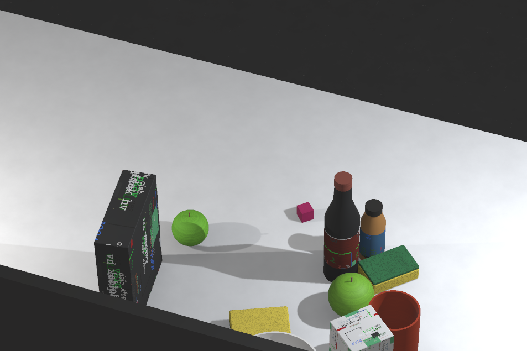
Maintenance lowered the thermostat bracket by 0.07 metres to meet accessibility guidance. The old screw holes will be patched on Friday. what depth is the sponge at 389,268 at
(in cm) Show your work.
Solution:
Physical size ≈ 6.4 cm
Edge pixels: (382, 252), (395, 286)
Apparent size = √((395 - 382)² + (286 - 252)²) = 36 px
Focal length ≈ 1960 px
Distance = focal length × physical size / apparent size = 1960 × 6.4 / 36 = 348.4 cm
